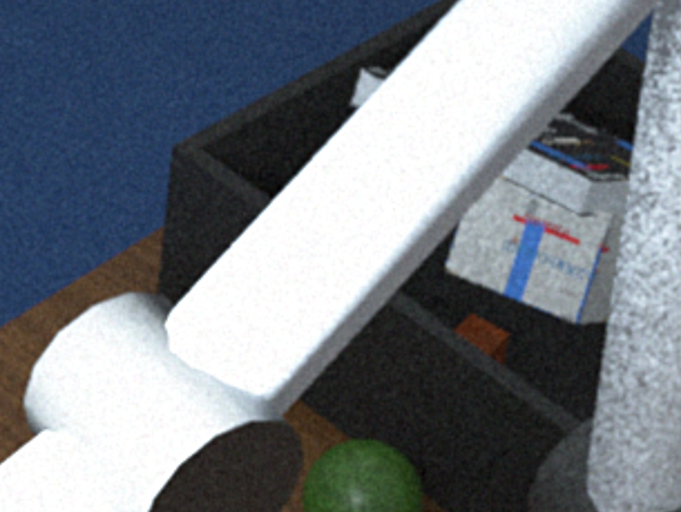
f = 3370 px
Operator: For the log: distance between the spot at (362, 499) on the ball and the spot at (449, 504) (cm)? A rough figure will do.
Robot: 10 cm
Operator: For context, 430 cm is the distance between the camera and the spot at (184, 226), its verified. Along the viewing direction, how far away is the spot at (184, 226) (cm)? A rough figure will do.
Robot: 430 cm
